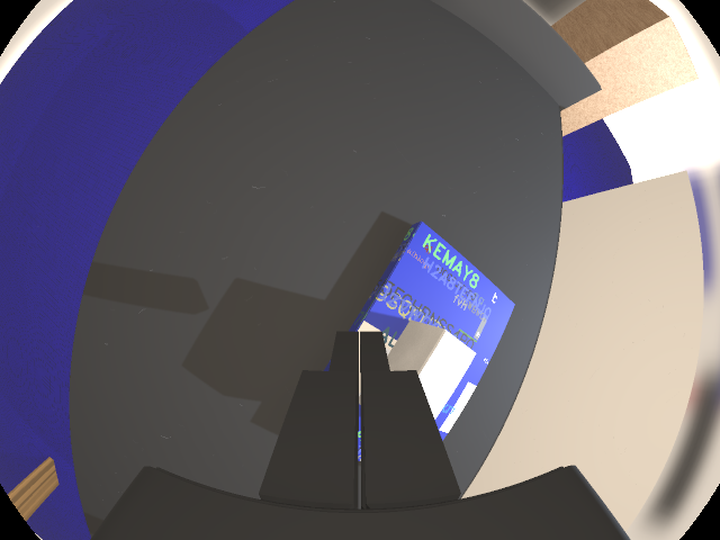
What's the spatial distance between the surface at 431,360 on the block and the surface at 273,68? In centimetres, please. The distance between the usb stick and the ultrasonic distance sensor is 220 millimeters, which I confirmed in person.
30.1
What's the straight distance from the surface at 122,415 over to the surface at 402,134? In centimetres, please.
39.5
